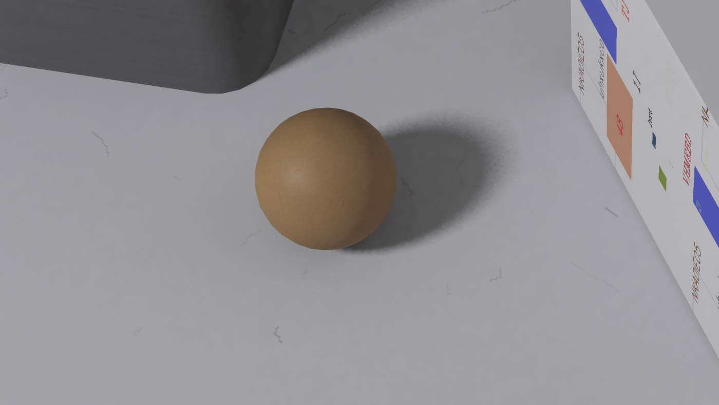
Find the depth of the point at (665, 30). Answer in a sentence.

Measured from the camera, the point at (665, 30) is 672 millimetres away.

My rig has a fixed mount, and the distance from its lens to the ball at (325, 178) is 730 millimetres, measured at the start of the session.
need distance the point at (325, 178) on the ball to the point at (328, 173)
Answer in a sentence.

Taking depth into account, the point at (325, 178) on the ball and the point at (328, 173) are 2 millimetres apart.

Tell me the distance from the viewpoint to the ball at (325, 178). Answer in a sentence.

The z-distance from the camera to the ball at (325, 178) is 730 millimetres.

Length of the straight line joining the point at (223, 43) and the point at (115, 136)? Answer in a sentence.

A straight line from the point at (223, 43) to the point at (115, 136) would be 47 millimetres long.

